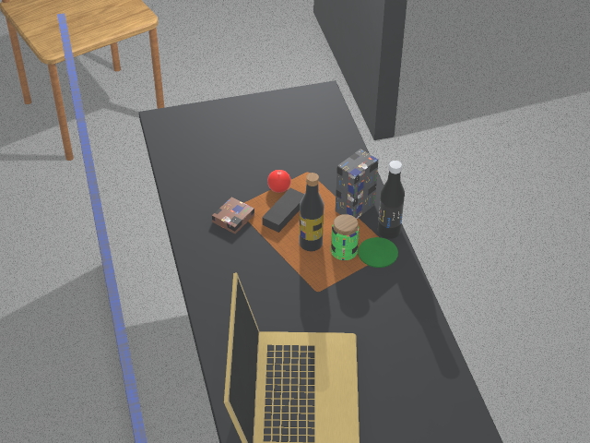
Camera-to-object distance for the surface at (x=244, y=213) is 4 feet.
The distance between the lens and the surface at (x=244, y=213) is 4 feet.
